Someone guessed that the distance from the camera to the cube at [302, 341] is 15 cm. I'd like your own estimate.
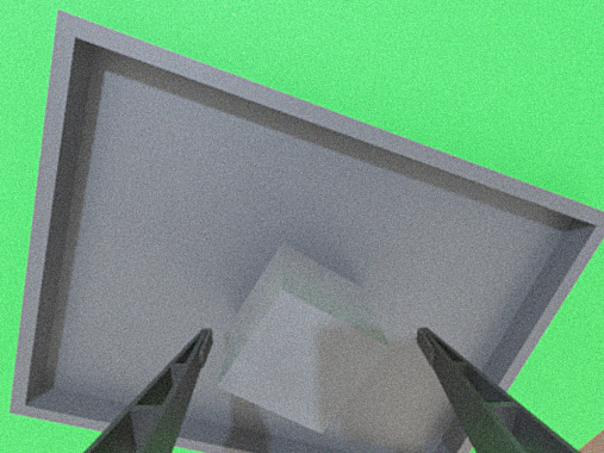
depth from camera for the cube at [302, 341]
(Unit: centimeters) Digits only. 13
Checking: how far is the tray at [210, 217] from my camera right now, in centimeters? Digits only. 16
